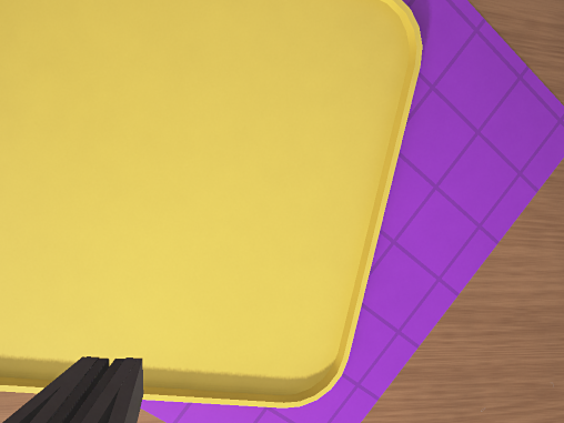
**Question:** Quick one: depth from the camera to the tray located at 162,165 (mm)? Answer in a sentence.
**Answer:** Along the camera's viewing axis, the tray located at 162,165 is 308 mm out.

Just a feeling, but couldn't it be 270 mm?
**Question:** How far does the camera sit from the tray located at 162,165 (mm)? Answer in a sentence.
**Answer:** The distance between the lens and the tray located at 162,165 is 308 mm.

